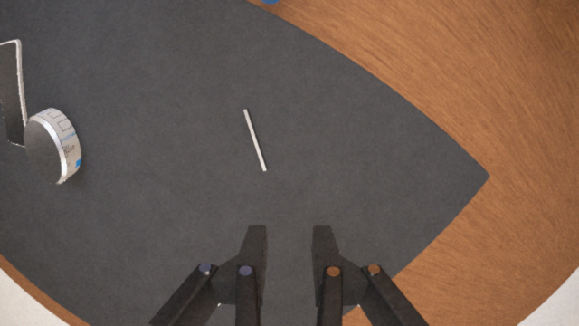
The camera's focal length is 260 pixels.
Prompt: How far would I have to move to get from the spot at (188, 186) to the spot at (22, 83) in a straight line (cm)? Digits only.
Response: 27

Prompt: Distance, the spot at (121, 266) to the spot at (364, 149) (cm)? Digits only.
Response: 37.6

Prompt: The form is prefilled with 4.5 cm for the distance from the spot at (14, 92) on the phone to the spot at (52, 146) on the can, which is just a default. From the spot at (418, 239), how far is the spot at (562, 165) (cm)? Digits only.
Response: 175.8

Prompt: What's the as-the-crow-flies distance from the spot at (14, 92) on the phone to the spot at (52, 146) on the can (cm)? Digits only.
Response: 13.1

